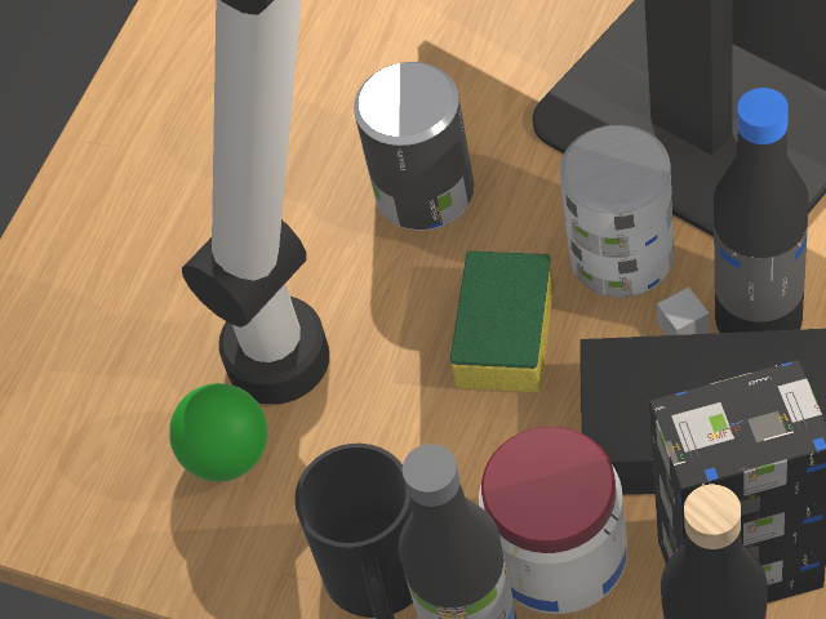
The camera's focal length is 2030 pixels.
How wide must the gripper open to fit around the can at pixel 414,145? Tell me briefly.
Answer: About 72 millimeters across.
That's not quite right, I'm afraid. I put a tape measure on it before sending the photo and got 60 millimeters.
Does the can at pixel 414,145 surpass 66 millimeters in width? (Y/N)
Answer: N
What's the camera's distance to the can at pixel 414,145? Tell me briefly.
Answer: 1167 millimeters from the camera.
